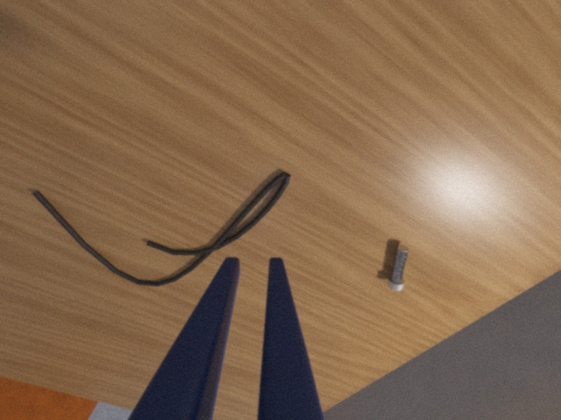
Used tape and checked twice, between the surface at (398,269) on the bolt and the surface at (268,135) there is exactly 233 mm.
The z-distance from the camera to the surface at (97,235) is 319 mm.
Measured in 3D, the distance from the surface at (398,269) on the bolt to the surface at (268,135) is 233 mm.
